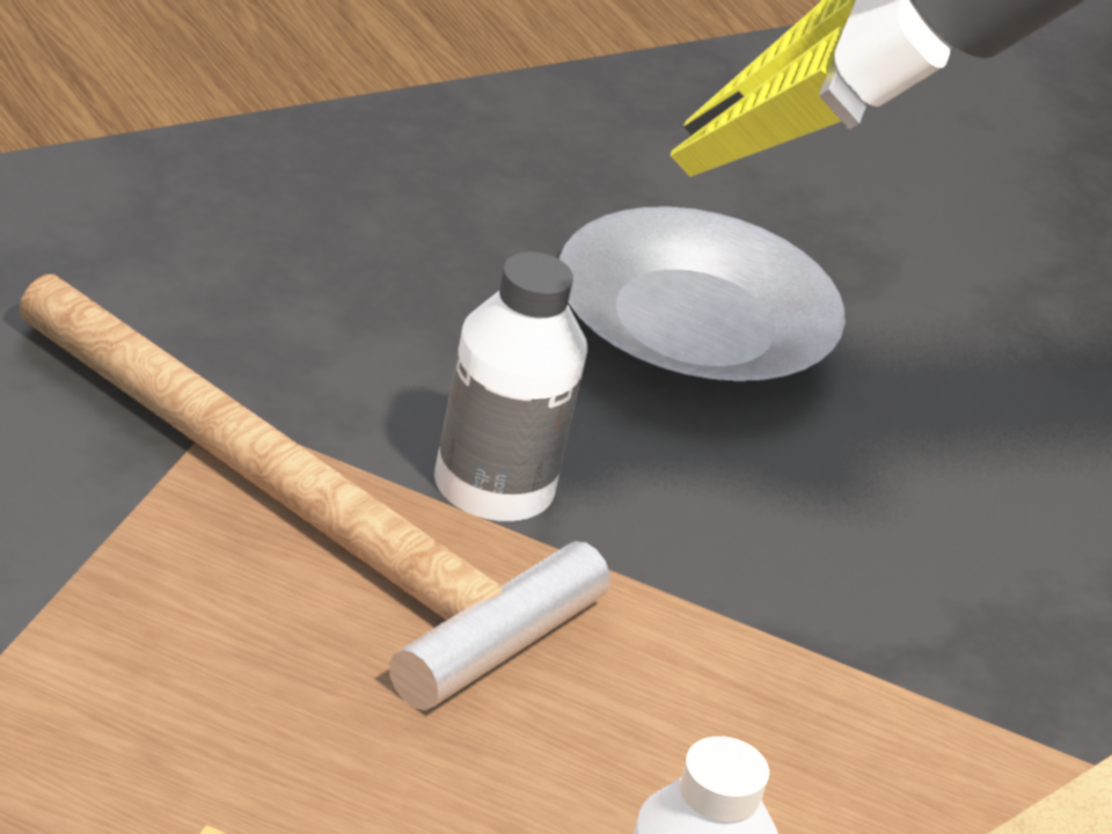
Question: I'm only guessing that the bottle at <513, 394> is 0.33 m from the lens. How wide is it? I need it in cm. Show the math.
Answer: Depth ≈ 138.7 cm
Endpoints: (454, 372), (576, 399)
Size in the image = sqrt((576 - 454)^2 + (399 - 372)^2) = 125 px
Focal length ≈ 3220 px
Actual size = depth * size in the image / focal length = 138.7 * 125 / 3220 = 5.4 cm
